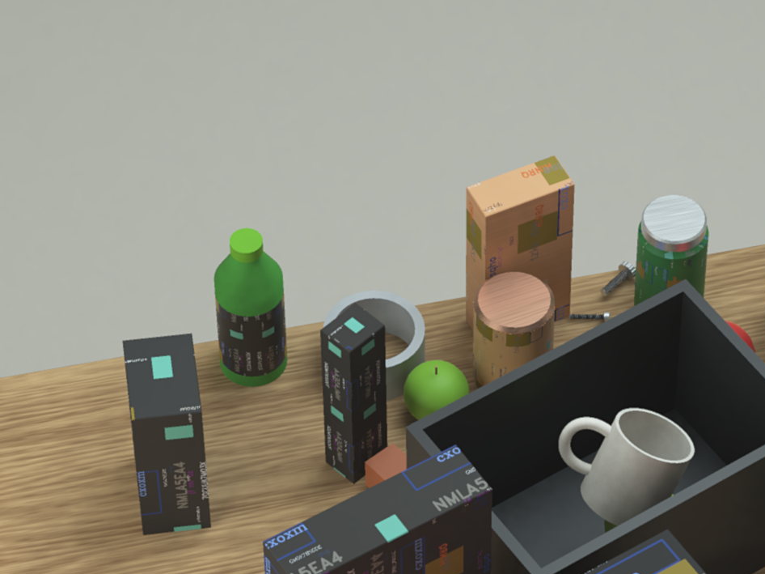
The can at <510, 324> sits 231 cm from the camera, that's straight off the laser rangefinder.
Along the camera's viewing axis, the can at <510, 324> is 231 cm out.
